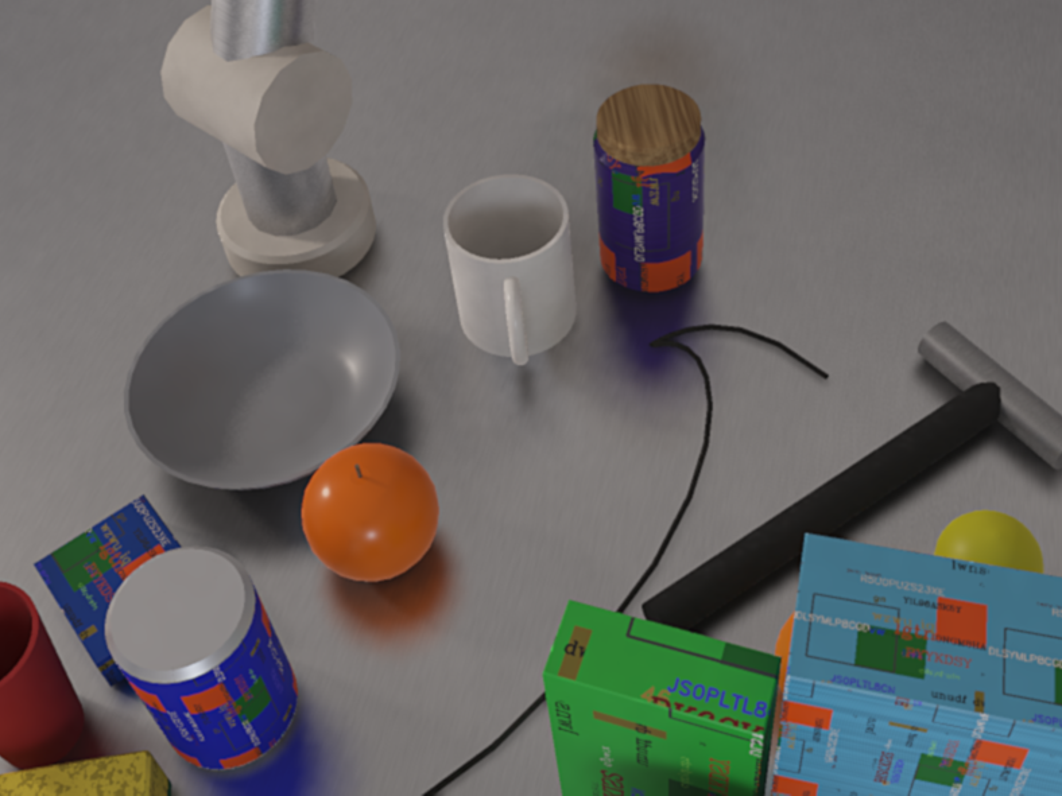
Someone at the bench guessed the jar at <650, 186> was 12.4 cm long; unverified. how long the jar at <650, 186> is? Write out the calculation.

Depth ≈ 87.4 cm
Opposite edges: (648, 84), (648, 291)
Span in the image = 291 - 84 = 207 px
Focal length ≈ 1330 px
Actual span = depth × span in the image / focal length = 87.4 × 207 / 1330 = 13.6 cm
